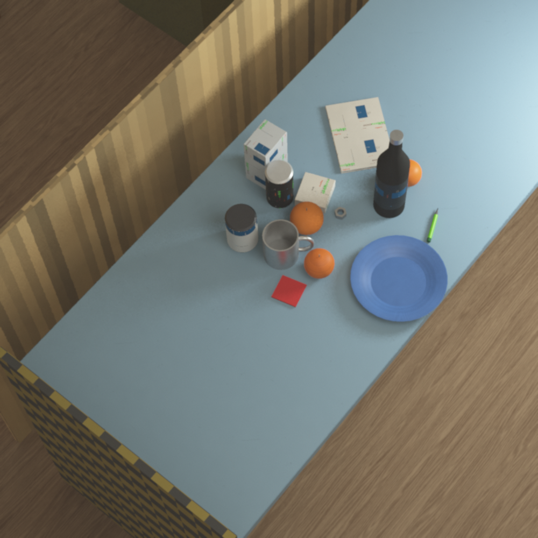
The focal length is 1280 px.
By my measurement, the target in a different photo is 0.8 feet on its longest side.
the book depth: 10.4 feet.
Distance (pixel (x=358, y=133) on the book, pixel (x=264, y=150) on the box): 1 foot.
